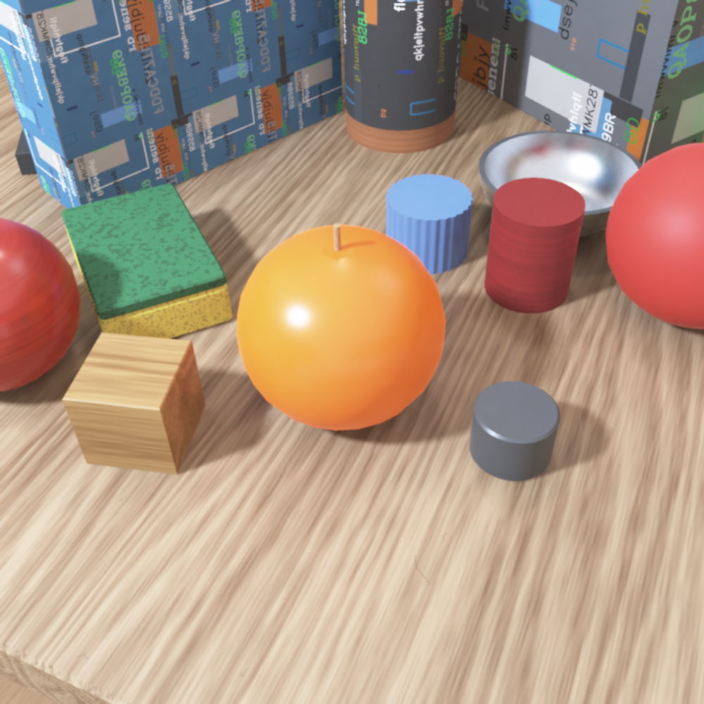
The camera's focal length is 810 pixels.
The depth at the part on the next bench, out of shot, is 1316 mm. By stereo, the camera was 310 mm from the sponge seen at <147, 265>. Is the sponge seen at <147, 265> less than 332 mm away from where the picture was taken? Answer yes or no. Yes
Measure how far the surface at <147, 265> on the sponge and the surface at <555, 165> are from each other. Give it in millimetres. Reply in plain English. I get 196 mm.
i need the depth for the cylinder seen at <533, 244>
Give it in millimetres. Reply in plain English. It's 298 mm away.
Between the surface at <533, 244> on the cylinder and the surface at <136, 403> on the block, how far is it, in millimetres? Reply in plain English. It comes to 152 mm.
